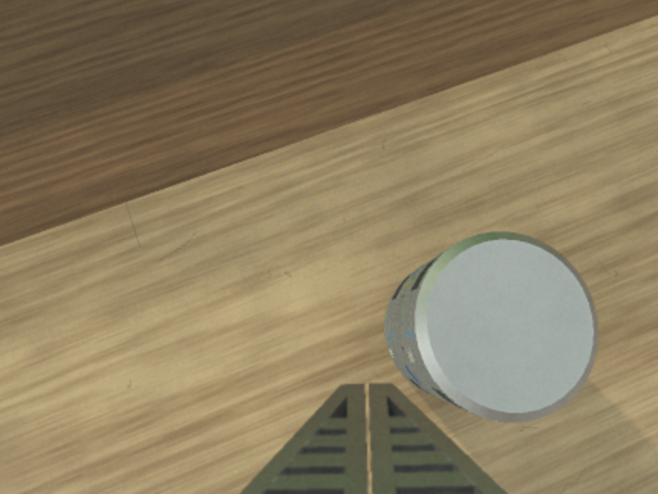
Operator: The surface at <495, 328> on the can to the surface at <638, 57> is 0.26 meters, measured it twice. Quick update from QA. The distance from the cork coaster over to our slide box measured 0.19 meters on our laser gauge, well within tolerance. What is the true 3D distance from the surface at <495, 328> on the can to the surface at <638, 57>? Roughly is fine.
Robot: Between the surface at <495, 328> on the can and the surface at <638, 57>, the distance is 0.26 meters.
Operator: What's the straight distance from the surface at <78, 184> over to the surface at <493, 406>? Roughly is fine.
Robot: As the crow flies, the surface at <78, 184> to the surface at <493, 406> is 0.27 meters.
